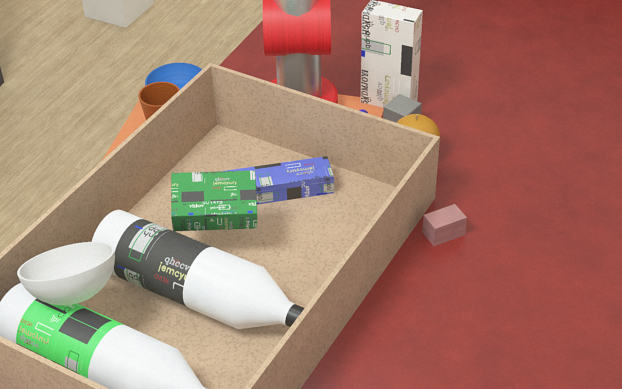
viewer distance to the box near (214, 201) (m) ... 1.43
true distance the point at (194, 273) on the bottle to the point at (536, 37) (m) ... 0.88
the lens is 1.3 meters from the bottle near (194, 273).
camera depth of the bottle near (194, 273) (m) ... 1.3
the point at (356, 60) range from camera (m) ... 1.78
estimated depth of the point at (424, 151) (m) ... 1.41
